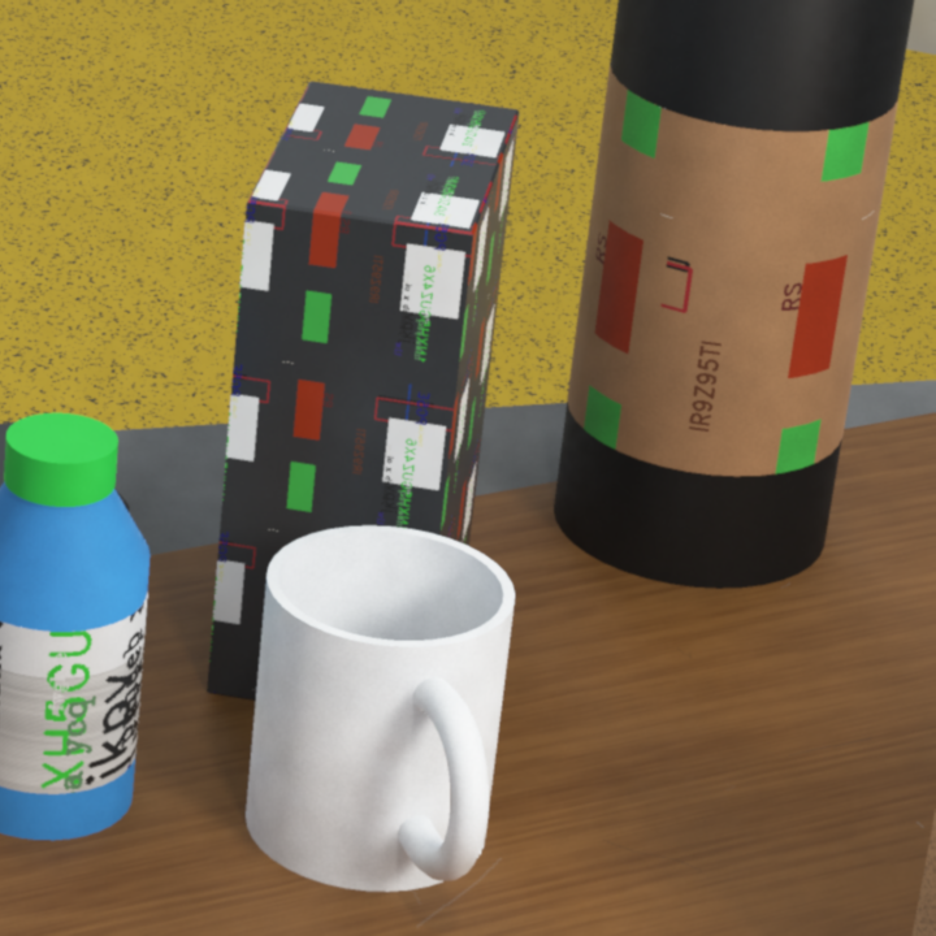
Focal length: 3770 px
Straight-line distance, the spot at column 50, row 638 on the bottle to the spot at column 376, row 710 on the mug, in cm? 8.9 cm.
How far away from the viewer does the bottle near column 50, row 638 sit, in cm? 100.8 cm.
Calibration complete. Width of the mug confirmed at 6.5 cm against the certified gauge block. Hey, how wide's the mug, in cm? 6.5 cm.
